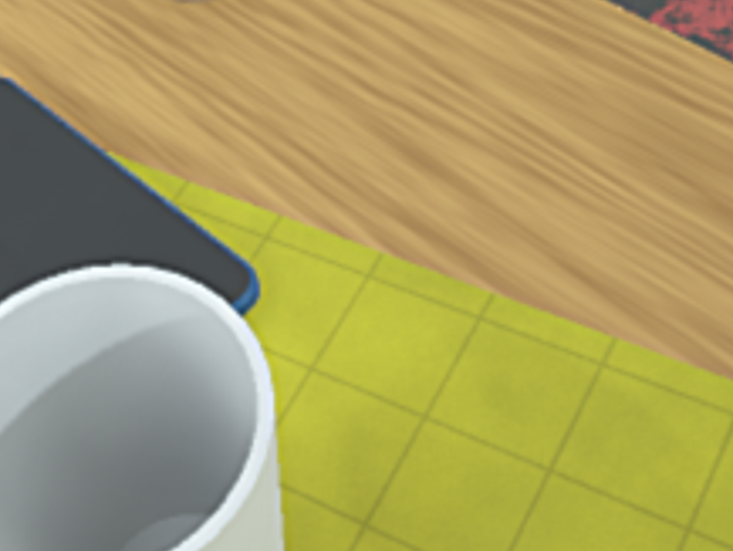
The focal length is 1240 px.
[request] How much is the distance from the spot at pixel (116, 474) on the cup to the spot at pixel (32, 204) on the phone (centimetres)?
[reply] 12.4 cm
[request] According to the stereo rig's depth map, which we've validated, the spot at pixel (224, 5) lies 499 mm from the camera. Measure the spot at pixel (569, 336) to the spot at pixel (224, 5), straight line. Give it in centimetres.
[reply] 20.1 cm
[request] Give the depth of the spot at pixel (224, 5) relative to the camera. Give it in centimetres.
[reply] 49.9 cm
